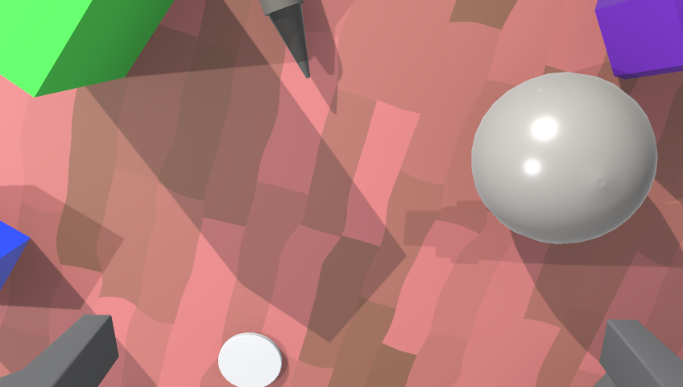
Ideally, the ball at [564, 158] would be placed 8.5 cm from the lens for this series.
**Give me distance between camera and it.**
10.9 cm.

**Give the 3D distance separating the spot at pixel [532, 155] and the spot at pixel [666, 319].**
10 cm.

